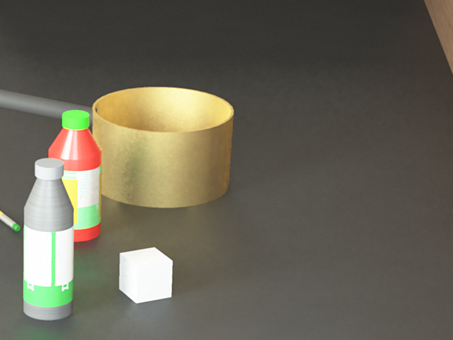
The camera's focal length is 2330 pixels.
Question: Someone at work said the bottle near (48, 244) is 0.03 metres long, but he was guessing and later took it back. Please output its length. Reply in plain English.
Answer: Estimated 0.17 metres.

